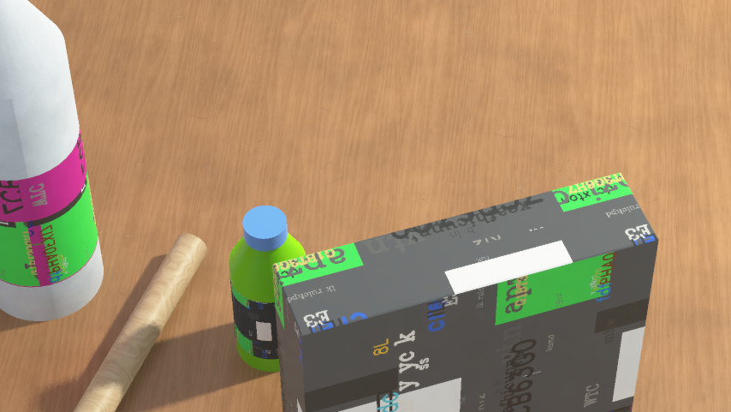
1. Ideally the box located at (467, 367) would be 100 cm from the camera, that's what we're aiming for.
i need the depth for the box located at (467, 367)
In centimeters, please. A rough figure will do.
116
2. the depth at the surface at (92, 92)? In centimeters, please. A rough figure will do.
161
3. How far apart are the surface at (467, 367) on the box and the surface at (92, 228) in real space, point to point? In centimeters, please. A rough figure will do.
38
